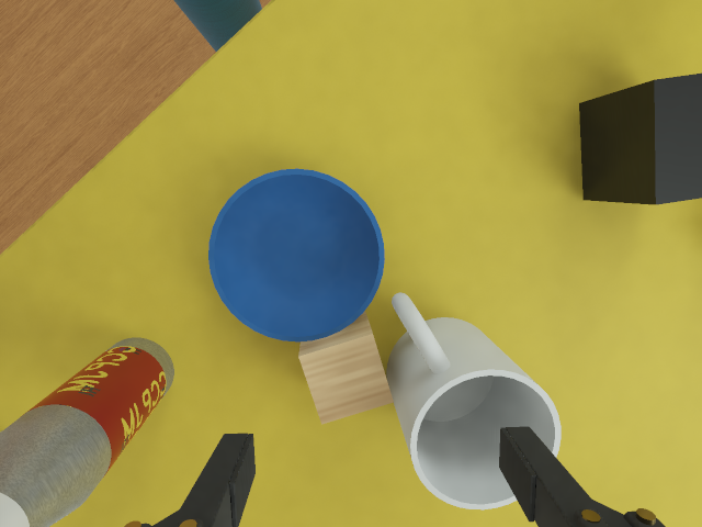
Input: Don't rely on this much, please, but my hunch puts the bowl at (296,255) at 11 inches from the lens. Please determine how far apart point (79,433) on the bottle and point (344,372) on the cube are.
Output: 4.9 inches
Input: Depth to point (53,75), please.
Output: 39 inches
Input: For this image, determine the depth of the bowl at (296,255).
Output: 10.5 inches
